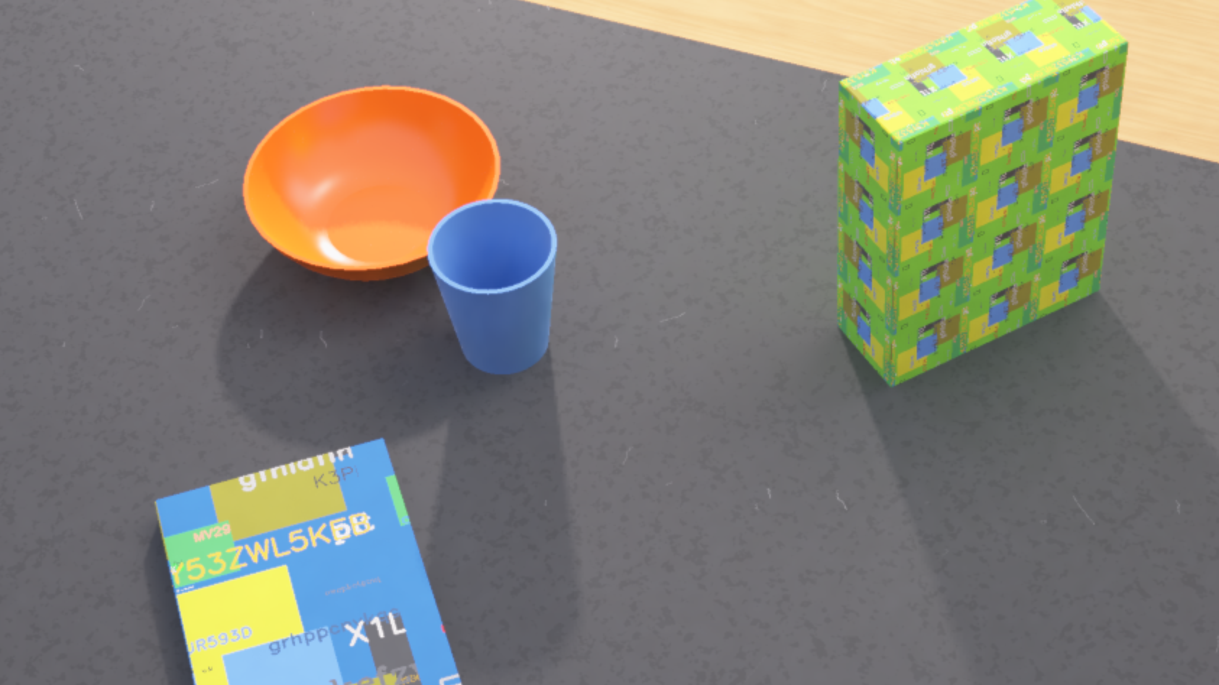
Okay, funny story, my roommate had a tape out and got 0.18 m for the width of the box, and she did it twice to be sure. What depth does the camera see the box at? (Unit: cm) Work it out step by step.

Actual span = 18.0 cm (as stated)
Edge pixels: (837, 246), (1118, 124)
Apparent span = √((1118 - 837)² + (246 - 124)²) = 306 px
Focal length ≈ 2380 px
Depth = focal length × actual span / apparent span = 2380 × 18.0 / 306 = 140.0 cm
